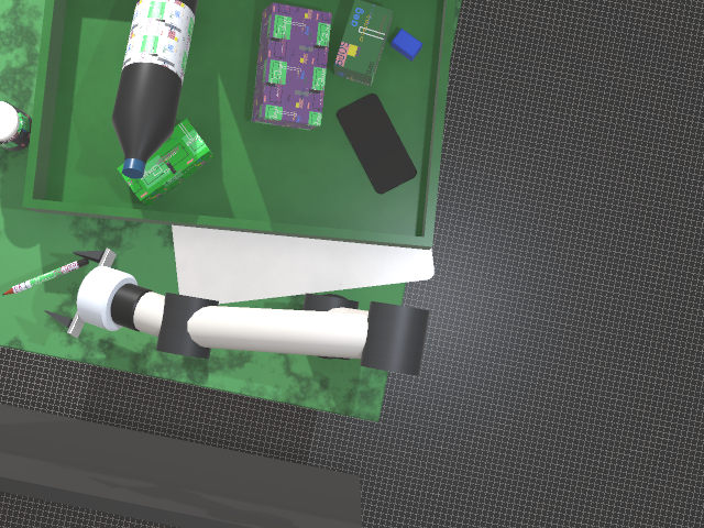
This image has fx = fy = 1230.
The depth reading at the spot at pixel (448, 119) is 263 cm.
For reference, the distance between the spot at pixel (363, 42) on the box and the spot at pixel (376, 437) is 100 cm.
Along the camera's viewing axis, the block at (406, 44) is 175 cm out.
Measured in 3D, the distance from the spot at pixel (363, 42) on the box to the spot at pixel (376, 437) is 100 cm.
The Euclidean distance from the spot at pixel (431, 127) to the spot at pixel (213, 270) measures 38 cm.
